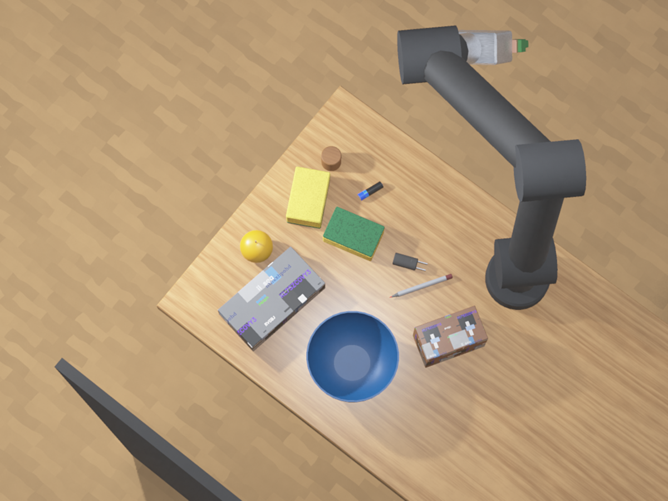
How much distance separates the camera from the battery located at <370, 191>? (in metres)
approximately 2.86 metres
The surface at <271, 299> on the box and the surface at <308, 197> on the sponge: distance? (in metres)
approximately 0.2 metres
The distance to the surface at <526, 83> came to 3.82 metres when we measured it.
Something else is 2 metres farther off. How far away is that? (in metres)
5.82 metres
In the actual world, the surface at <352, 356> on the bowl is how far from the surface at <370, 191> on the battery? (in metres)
approximately 0.32 metres
